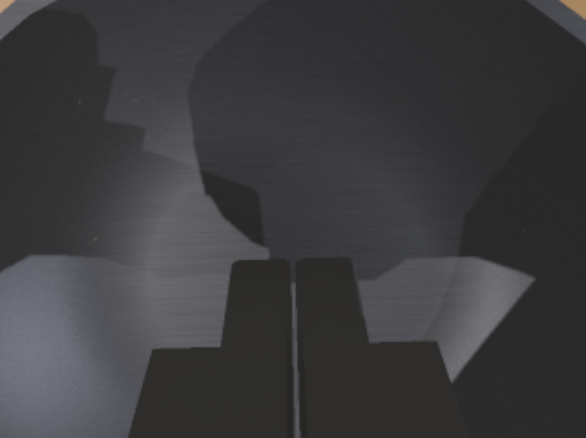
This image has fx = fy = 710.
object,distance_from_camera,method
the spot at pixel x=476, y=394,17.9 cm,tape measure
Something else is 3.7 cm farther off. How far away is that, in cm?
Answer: 21.6 cm
